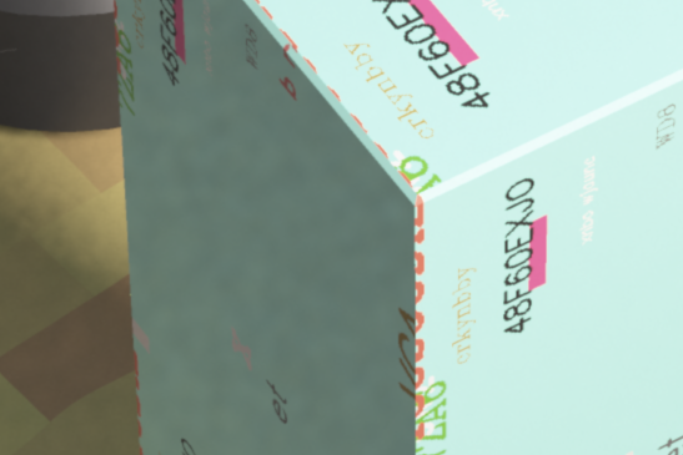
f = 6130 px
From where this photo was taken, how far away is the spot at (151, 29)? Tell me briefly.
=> Roughly 29.6 in from the viewpoint.
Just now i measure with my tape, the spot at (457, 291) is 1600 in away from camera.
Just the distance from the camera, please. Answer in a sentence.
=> That 1600 in doesn't fit this picture. I'd estimate 28.1 in.
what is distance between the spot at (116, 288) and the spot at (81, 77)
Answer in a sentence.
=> I'd say 1.3 in.
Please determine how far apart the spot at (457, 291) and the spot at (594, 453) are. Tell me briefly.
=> roughly 1.9 in
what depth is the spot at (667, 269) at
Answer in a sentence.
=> The depth is 28.9 in.
